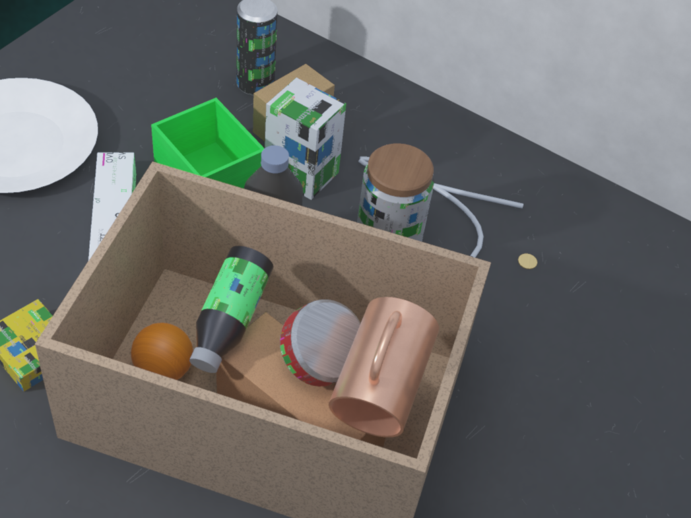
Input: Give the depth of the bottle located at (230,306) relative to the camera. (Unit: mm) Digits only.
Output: 1093
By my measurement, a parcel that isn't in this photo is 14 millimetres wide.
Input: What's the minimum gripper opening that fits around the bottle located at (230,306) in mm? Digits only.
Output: 49
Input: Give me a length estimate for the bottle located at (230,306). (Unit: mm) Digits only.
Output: 137
